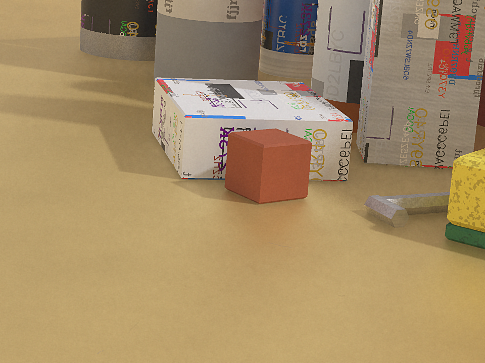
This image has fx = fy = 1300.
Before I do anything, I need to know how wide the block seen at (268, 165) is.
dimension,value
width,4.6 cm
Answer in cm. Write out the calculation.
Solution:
True size ≈ 4.6 cm (as stated)
So the width is 4.6 cm.
